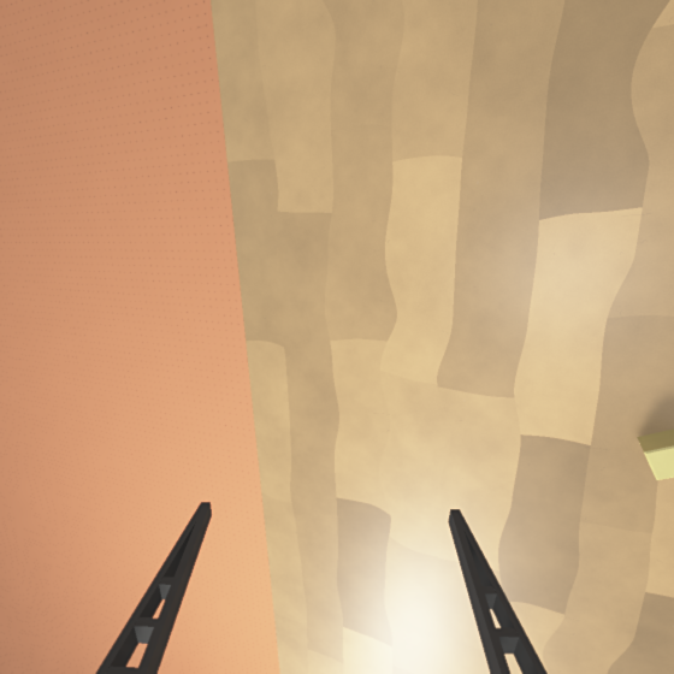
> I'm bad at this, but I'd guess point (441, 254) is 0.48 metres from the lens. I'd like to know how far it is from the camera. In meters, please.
0.356
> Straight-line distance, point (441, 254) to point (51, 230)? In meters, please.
1.728
